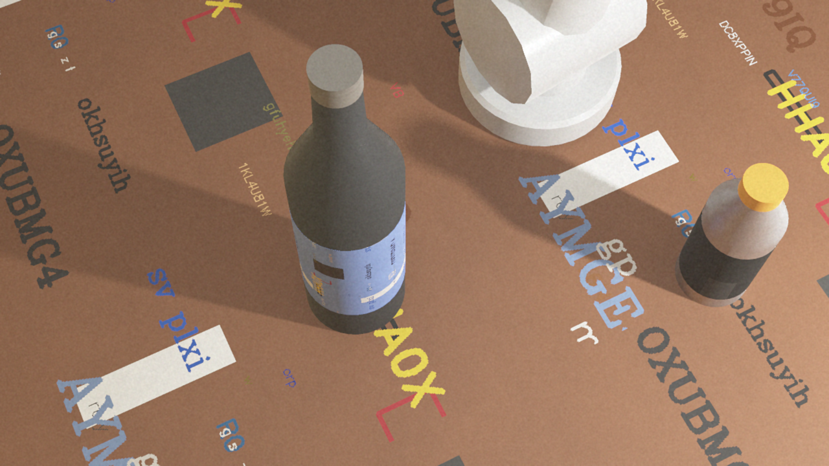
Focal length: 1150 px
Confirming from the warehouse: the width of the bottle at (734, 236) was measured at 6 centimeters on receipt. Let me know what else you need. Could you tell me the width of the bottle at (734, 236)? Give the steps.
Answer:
Real span ≈ 6.0 cm (given)
No estimate is needed, so the answer is 6.0 cm.
